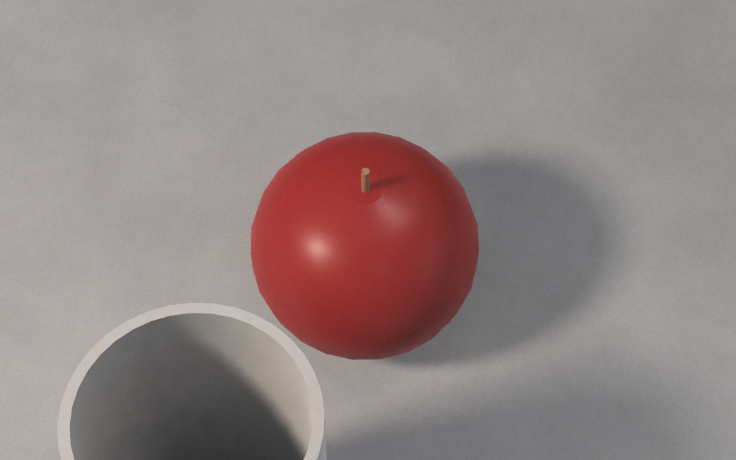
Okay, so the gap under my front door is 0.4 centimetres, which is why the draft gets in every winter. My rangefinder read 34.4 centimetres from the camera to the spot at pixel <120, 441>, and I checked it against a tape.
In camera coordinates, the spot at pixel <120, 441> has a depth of 34.4 centimetres.
